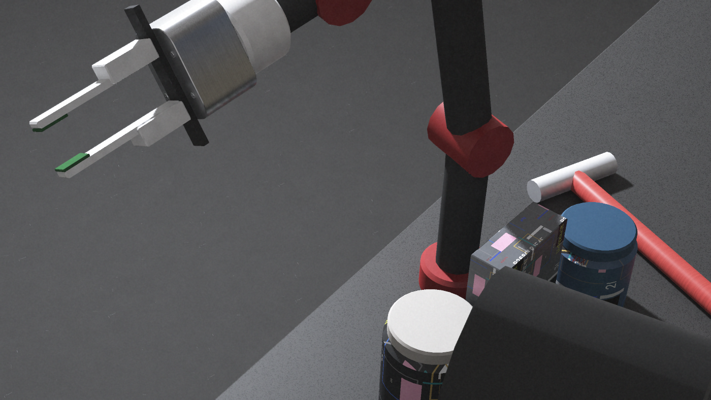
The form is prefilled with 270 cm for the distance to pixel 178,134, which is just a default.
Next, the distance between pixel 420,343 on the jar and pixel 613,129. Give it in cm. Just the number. 56
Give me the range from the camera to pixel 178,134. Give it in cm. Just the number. 272
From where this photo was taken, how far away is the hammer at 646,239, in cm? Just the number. 126.7
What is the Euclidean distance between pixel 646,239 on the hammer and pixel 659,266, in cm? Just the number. 3.3
